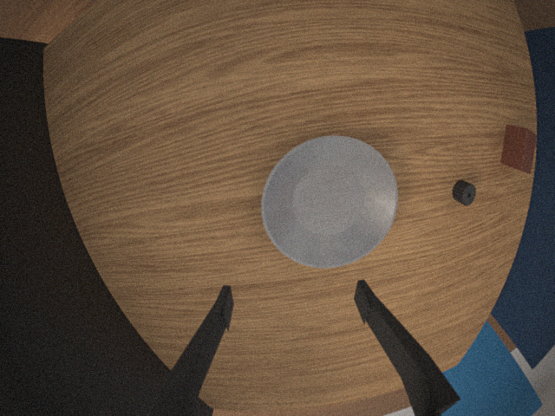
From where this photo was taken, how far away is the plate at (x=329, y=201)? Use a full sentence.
The distance from the camera to the plate at (x=329, y=201) is 0.236 metres.

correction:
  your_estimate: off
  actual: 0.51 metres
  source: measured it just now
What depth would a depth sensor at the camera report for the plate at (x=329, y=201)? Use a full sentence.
The plate at (x=329, y=201) has a depth from the camera of 0.51 metres.

